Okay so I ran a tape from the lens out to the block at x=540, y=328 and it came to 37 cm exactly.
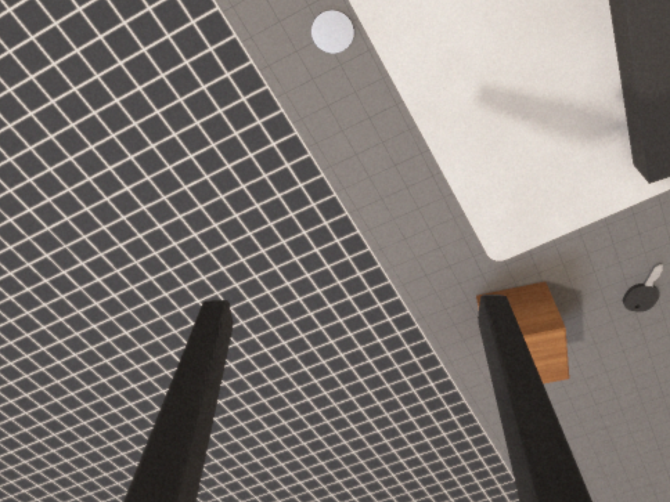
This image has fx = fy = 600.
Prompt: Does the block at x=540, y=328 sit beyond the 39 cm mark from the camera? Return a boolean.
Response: false

